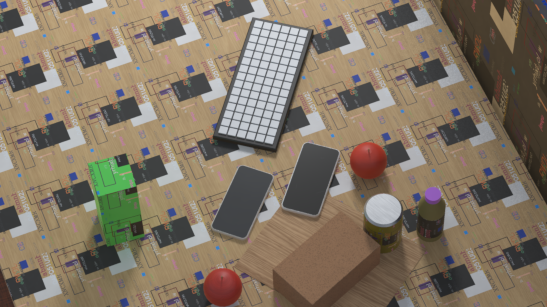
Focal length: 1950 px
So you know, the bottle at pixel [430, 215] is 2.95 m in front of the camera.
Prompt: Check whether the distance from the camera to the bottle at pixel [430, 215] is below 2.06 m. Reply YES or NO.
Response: NO

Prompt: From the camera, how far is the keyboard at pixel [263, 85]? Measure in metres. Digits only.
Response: 3.16

